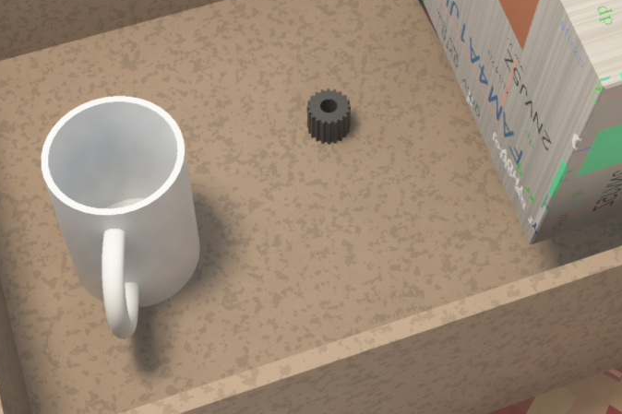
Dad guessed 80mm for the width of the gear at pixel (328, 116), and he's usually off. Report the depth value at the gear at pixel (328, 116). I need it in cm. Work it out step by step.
Real span ≈ 2.3 cm
Endpoints: (307, 116), (350, 116)
Span in pixels = 350 - 307 = 43 px
Focal length ≈ 1240 px
Depth = focal length · real span / span in pixels = 1240 · 2.3 / 43 = 66.3 cm
